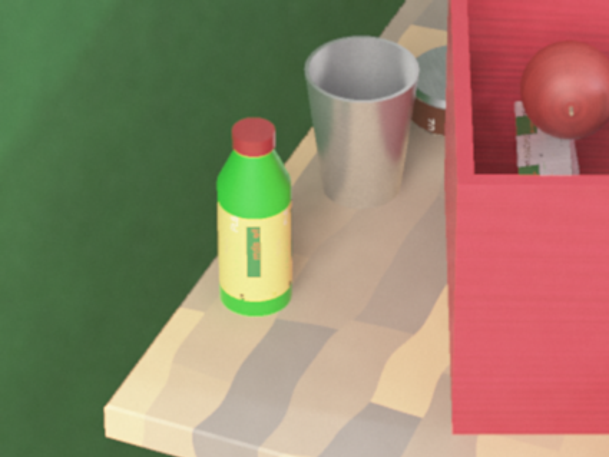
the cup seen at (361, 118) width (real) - 7 cm
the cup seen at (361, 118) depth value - 317 cm
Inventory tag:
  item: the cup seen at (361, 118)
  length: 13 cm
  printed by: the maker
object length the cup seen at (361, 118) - 13 cm
